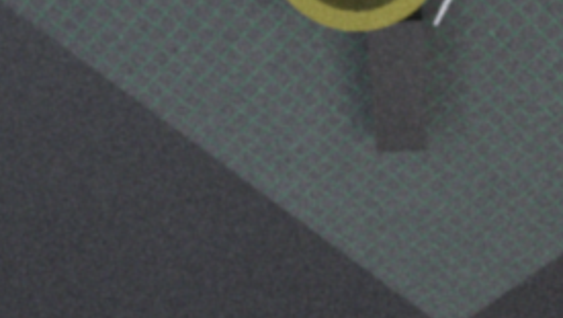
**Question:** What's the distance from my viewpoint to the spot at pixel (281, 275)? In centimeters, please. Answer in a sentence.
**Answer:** Along the camera's viewing axis, the spot at pixel (281, 275) is 57.2 centimetres out.

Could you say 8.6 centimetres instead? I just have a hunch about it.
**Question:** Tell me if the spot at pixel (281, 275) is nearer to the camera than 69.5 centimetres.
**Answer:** Yes

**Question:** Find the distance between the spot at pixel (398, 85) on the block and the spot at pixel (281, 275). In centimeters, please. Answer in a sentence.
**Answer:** The direct distance between the spot at pixel (398, 85) on the block and the spot at pixel (281, 275) works out to 21.8 centimetres.

